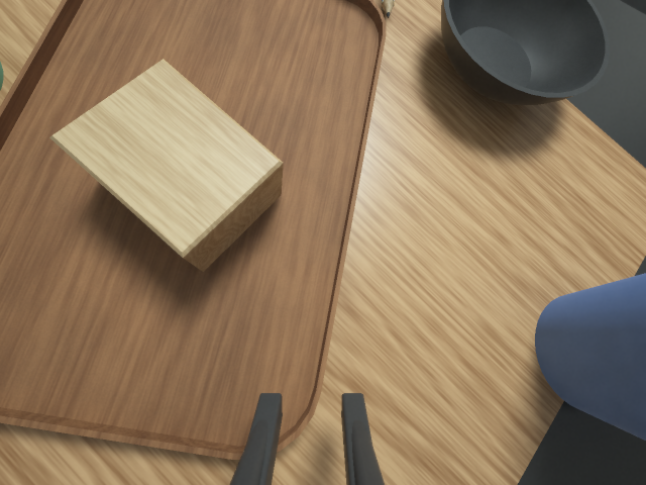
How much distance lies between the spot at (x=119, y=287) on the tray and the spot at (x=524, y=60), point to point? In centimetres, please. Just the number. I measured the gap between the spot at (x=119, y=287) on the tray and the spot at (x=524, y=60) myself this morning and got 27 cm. 27
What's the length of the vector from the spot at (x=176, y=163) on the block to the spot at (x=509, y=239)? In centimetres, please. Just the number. 17.1
